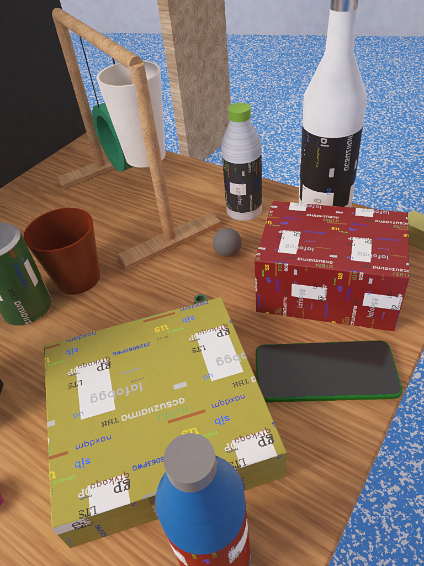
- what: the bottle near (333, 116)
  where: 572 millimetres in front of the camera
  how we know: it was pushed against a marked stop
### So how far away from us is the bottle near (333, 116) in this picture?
572 millimetres.

